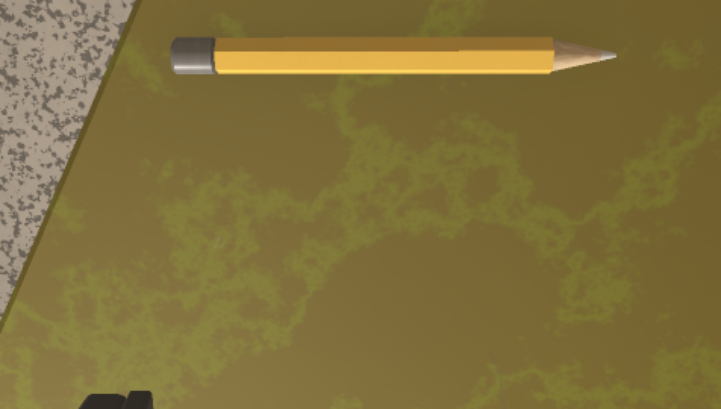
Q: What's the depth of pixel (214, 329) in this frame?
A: 309mm.
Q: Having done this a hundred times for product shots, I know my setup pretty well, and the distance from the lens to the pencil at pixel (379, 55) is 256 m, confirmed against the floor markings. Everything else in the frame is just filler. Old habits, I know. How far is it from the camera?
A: It looks closer to 256mm, so I'd double-check that 256 m.
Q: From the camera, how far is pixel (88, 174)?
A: 286mm.
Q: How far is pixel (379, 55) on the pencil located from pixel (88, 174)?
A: 98mm.
